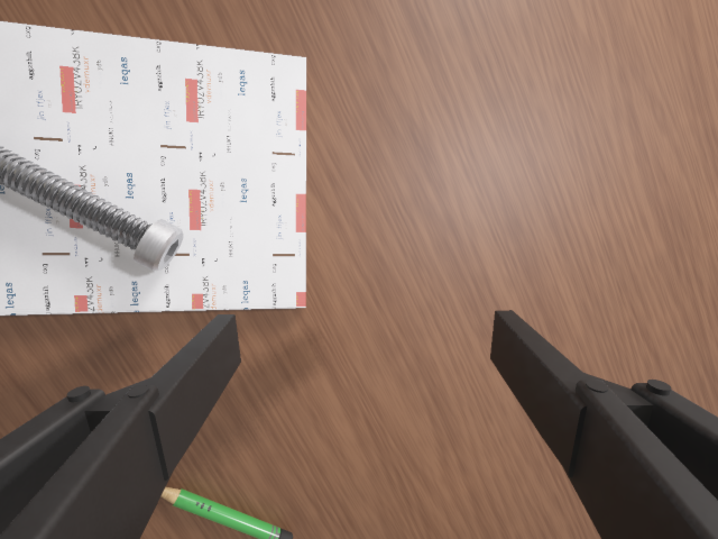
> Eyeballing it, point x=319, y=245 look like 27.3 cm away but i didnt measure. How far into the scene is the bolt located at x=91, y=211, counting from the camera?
16.2 cm
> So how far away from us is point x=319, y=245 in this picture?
21.4 cm
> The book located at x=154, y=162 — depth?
18.2 cm
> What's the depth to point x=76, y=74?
17.2 cm
